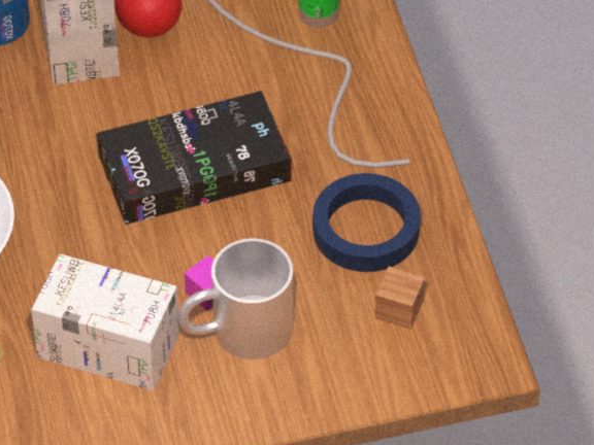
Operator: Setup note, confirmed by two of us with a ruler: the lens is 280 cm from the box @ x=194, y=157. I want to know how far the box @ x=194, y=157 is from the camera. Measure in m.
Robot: 2.8 m
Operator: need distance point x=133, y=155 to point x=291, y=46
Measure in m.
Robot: Approx. 0.23 m
